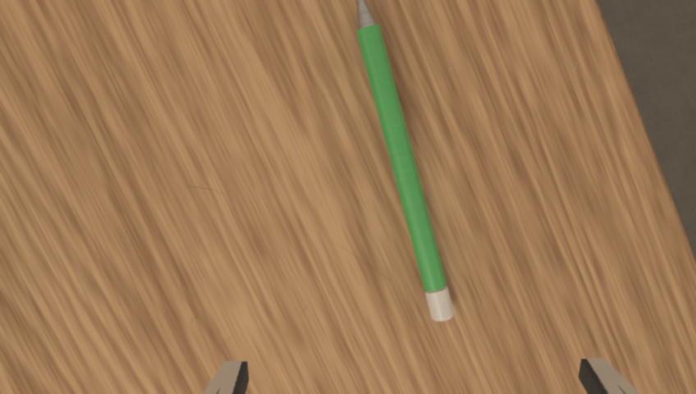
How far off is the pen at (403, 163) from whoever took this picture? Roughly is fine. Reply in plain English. The pen at (403, 163) sits about 24 cm away.
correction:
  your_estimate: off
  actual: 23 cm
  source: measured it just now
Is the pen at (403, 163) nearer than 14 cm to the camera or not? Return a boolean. False
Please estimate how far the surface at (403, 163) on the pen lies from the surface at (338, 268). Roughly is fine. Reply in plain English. Straight line: 5 cm.
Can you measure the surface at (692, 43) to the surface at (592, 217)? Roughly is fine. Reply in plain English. 112 cm
